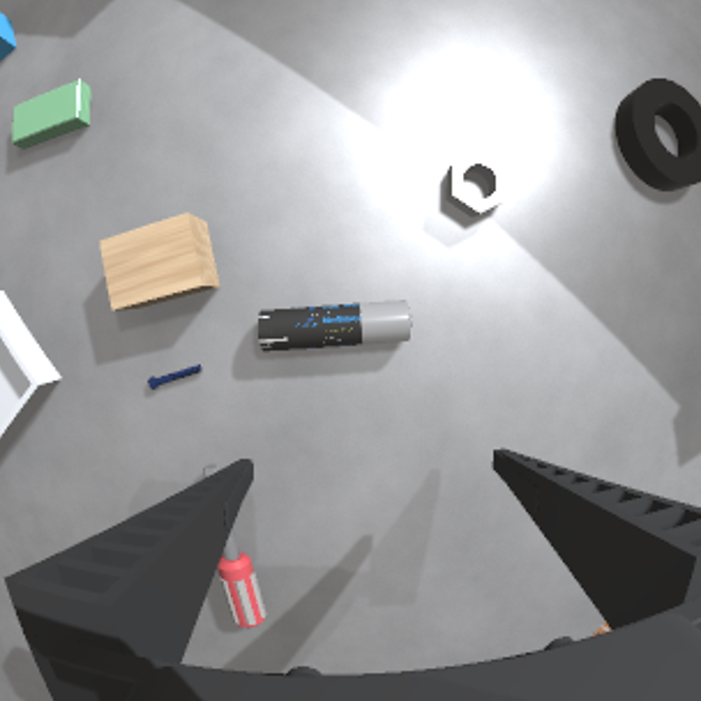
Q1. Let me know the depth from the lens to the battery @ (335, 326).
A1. 191 mm.

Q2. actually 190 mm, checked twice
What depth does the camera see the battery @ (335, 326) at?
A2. 190 mm.

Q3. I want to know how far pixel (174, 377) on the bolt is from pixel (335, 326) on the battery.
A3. 83 mm.

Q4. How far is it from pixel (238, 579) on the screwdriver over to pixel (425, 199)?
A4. 207 mm.

